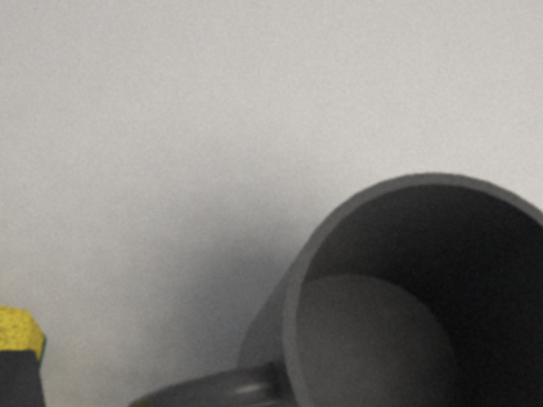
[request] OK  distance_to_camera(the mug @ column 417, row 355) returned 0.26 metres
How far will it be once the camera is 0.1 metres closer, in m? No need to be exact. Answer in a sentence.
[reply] That would be 0.16 metres.
